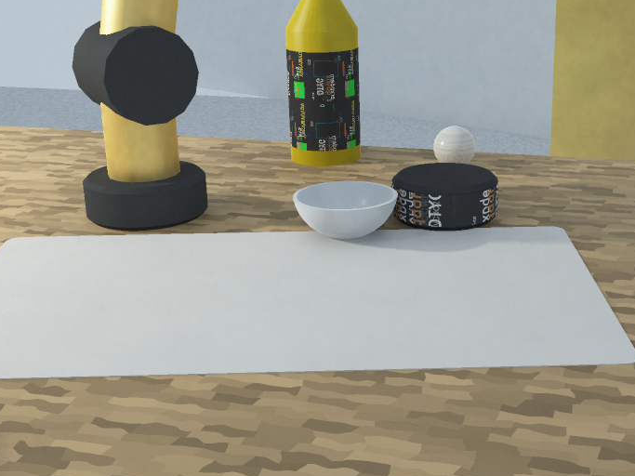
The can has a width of 7.8 cm.
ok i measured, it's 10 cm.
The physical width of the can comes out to 10 cm.
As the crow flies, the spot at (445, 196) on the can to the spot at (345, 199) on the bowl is 11.4 cm.
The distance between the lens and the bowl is 105.2 cm.
